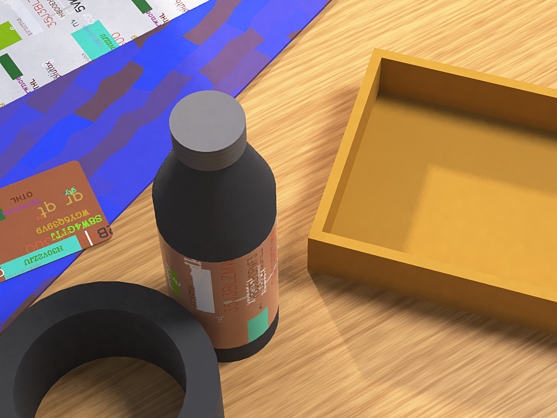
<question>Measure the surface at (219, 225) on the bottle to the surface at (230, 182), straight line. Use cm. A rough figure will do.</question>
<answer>2</answer>
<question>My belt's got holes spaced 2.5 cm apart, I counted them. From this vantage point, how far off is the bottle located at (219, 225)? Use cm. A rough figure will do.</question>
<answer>52</answer>
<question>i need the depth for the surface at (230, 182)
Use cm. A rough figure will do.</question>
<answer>51</answer>
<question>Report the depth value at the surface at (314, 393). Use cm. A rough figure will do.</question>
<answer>61</answer>
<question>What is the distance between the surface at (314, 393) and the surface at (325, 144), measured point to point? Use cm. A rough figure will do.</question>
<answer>15</answer>
